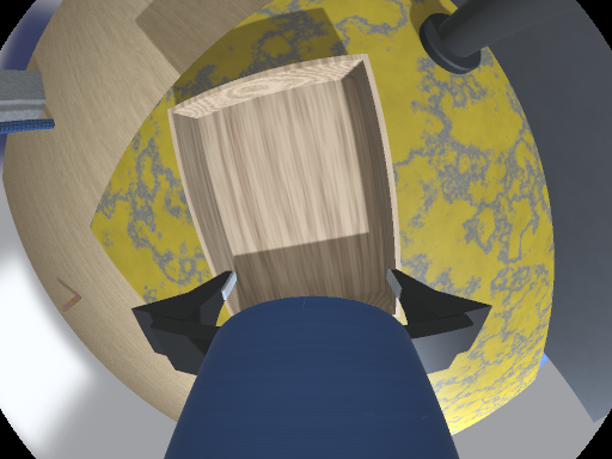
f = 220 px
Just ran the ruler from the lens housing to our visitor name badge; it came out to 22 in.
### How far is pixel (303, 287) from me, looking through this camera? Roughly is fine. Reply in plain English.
About 11 in.

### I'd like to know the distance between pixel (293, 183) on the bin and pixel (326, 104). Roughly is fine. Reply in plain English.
4 in

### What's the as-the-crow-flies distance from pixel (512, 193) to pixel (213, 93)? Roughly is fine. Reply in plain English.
16 in

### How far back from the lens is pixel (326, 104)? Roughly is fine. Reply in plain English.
The camera is 8 in from pixel (326, 104).

